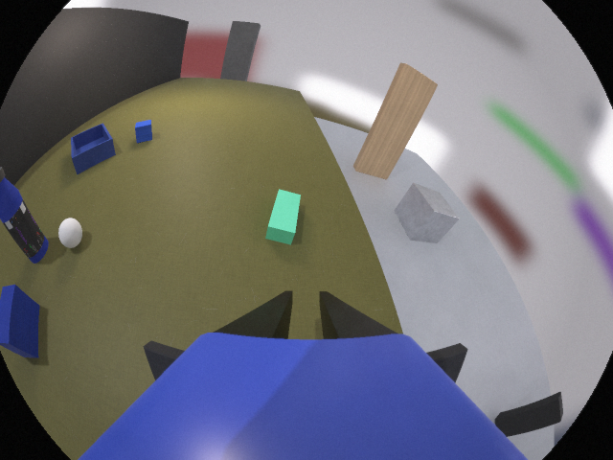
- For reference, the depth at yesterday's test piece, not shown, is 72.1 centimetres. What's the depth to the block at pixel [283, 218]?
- 28.9 centimetres.
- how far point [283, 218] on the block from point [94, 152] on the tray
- 46.5 centimetres.
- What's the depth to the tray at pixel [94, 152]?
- 25.3 centimetres.
